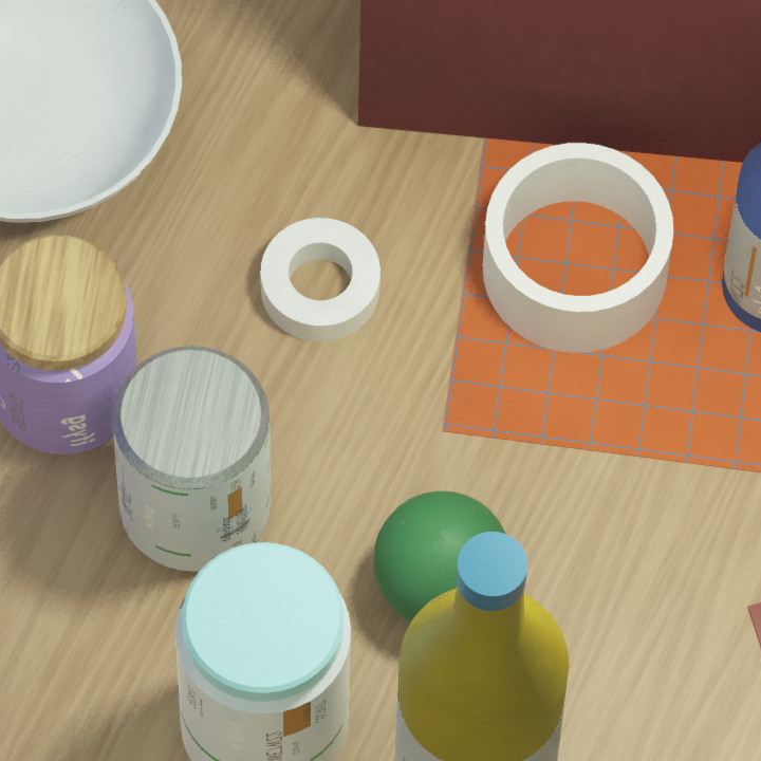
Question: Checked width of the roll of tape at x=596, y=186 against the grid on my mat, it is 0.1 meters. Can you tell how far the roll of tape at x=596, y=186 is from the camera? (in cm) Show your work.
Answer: Physical size = 10.0 cm (as stated)
Edges: (486, 234), (669, 261)
Size in pixels = sqrt((669 - 486)**2 + (261 - 234)**2) = 185 px
Focal length ~ 5370 px
Depth = focal length * physical size / size in pixels = 5370 * 10.0 / 185 = 290.3 cm
